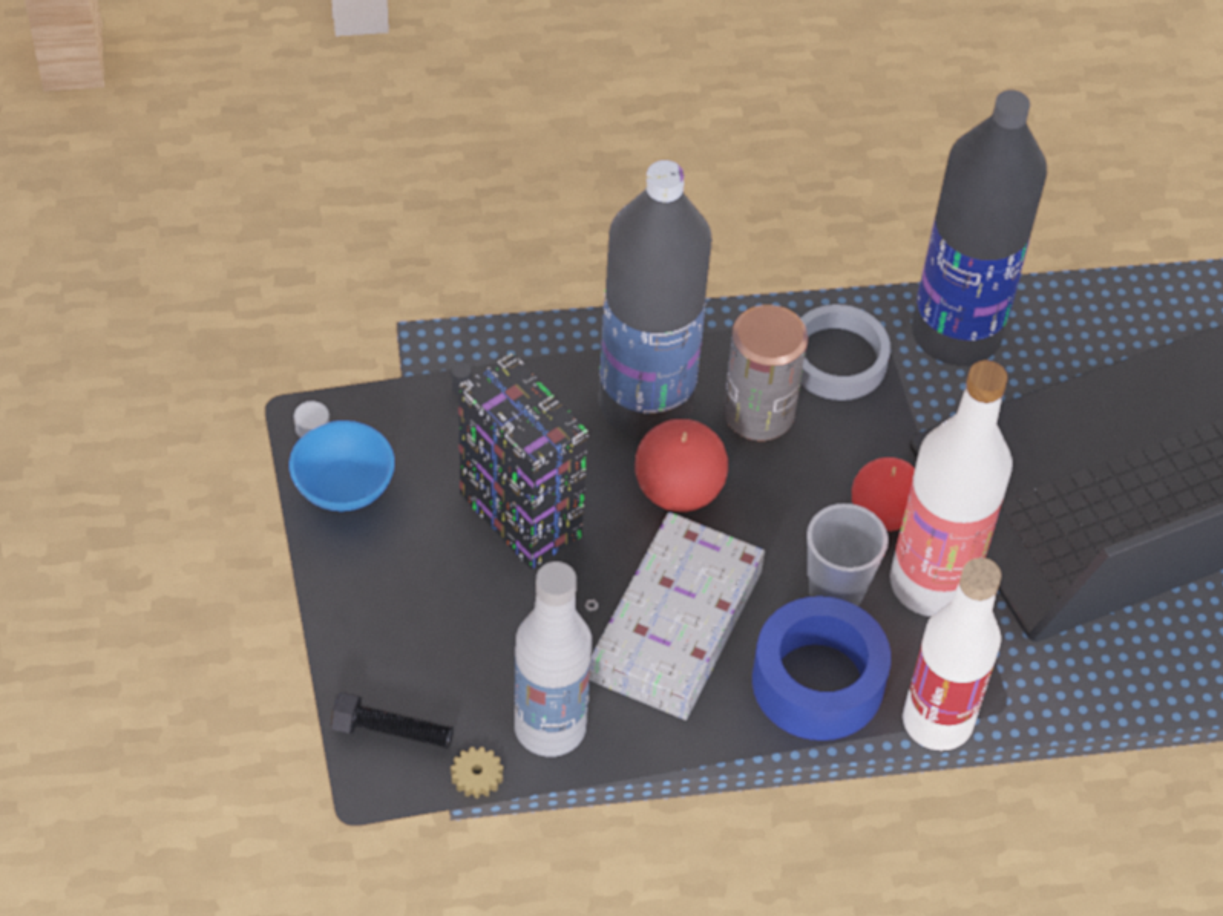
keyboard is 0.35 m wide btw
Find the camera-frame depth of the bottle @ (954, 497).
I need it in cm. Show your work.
Actual size ≈ 7.4 cm
Opposite edges: (914, 477), (1001, 499)
Size in pixels = √((1001 − 914)² + (499 − 477)²) = 90 px
Focal length ≈ 2600 px
Depth = focal length × actual size ÷ size in pixels = 2600 × 7.4 ÷ 90 = 213.8 cm
